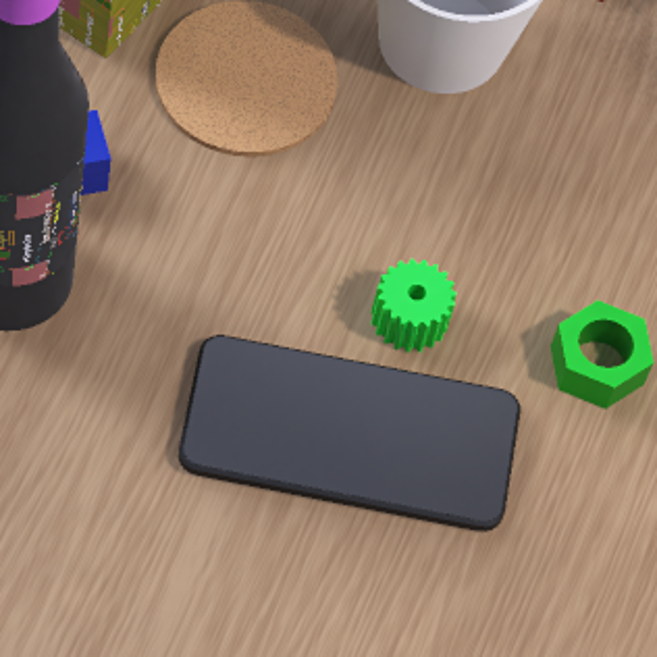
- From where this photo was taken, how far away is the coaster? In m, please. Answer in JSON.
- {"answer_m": 1.44}
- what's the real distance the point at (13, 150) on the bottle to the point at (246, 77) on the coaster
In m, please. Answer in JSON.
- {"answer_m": 0.22}
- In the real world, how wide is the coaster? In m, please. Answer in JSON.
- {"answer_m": 0.08}
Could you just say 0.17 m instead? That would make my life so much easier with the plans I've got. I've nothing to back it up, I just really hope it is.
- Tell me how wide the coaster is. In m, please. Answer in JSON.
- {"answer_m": 0.08}
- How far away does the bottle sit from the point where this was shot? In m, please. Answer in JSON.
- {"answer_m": 1.26}
